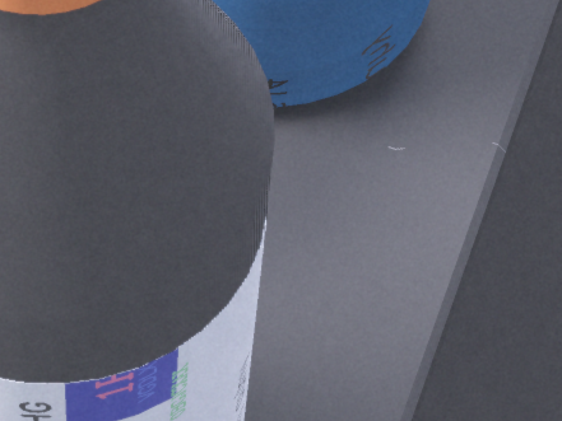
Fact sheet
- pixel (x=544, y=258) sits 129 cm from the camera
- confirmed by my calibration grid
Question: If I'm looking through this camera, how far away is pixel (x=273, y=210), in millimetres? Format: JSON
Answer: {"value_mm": 522}

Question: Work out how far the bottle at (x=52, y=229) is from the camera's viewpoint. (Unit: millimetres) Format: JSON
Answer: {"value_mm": 325}

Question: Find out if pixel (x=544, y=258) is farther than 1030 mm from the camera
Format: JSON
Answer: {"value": true}

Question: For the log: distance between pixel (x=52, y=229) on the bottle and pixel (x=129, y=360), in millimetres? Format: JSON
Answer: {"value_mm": 35}

